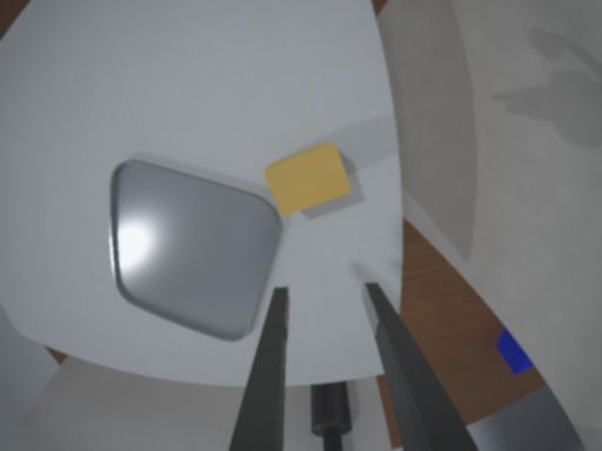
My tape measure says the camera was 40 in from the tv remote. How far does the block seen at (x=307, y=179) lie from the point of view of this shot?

6.8 in or so.

